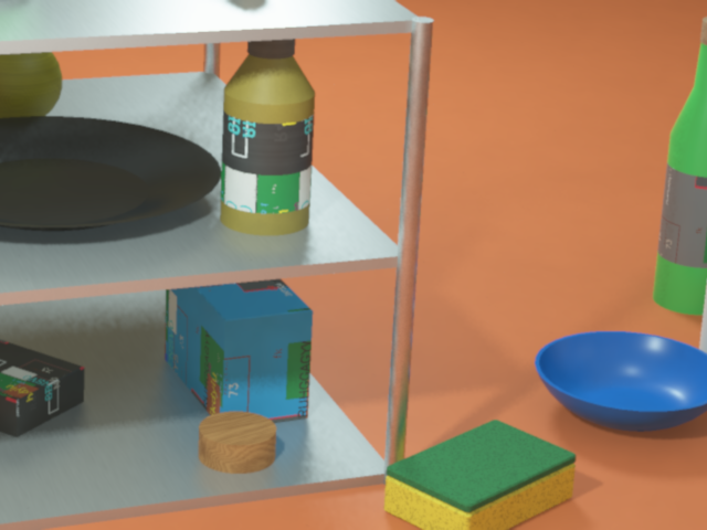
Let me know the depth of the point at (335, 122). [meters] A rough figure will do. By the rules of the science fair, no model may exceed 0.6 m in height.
2.1

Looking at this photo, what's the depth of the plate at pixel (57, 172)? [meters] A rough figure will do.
1.5

